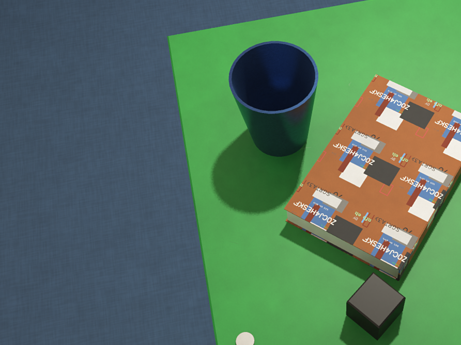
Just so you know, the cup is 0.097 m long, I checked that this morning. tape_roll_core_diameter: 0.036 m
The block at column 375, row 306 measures 0.036 m across.
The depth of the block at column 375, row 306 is 0.589 m.
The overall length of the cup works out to 0.097 m.
